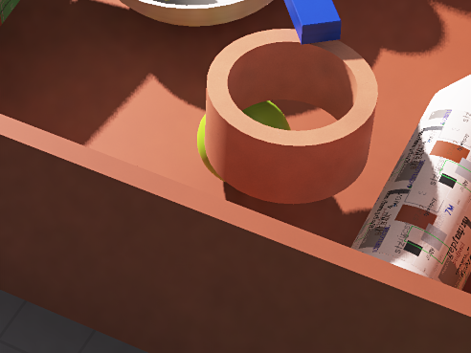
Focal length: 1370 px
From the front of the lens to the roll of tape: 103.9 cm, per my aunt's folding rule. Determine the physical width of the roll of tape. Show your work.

Depth ≈ 103.9 cm (your figure)
Edges: (206, 103), (371, 129)
Size in pixels = √((371 - 206)² + (129 - 103)²) = 167 px
True size = depth × size in pixels / focal length = 103.9 × 167 / 1370 = 12.7 cm
